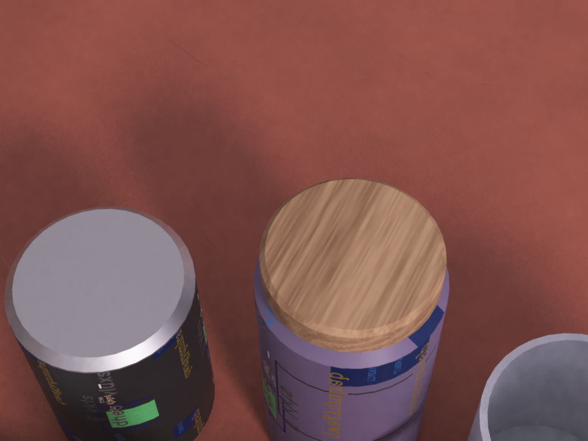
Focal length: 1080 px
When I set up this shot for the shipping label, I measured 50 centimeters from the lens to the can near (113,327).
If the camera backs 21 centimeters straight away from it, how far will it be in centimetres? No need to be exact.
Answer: 71 centimeters
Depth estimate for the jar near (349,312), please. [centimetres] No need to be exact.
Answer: 45 centimeters
